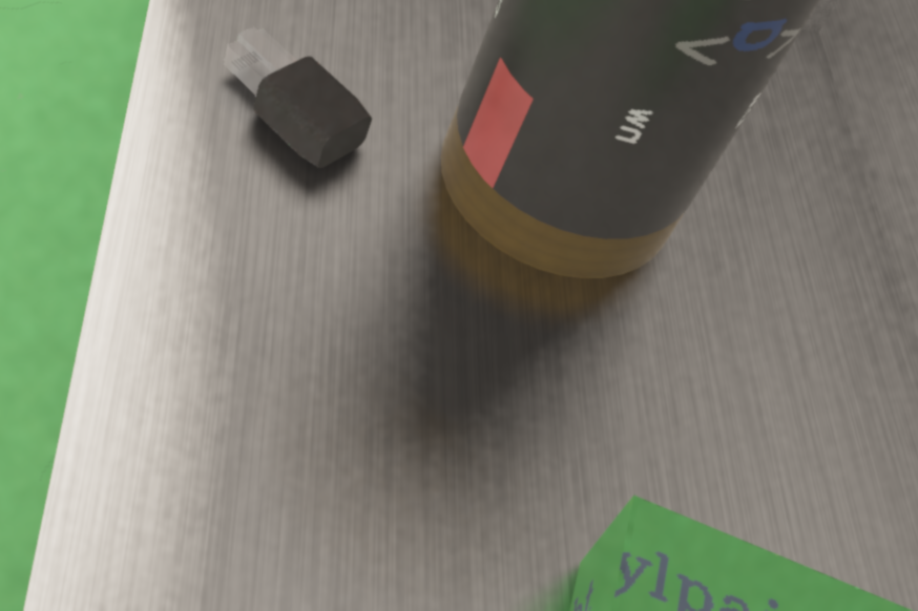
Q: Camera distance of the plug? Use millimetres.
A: 301 mm
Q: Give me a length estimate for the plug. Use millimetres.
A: 40 mm
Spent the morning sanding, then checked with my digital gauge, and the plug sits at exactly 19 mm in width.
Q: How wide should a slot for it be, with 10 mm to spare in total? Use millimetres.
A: 29 mm
